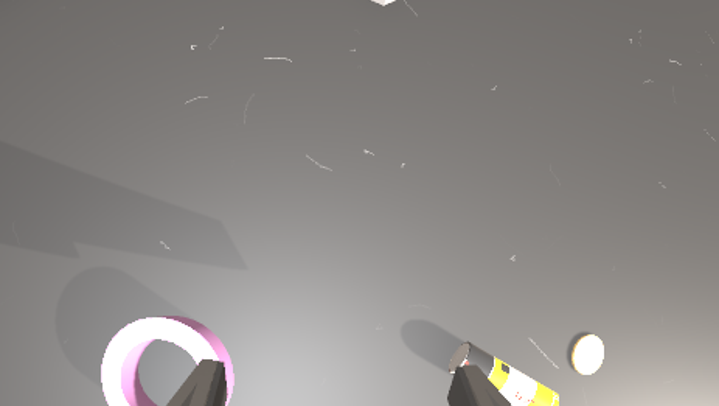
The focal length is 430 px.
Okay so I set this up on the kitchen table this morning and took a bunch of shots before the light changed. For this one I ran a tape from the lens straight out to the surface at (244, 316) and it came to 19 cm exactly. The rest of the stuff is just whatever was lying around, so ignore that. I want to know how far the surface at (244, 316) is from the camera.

19 cm

